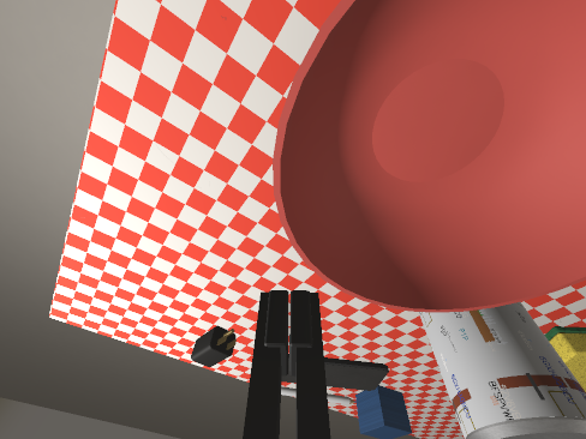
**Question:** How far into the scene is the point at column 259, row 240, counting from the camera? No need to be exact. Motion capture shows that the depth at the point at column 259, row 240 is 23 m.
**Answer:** It looks closer to 23 cm, so I'd double-check that 23 m.

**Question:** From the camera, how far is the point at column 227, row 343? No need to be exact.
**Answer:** 31 cm

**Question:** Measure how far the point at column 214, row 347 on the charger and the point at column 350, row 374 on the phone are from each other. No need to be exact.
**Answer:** 19 cm

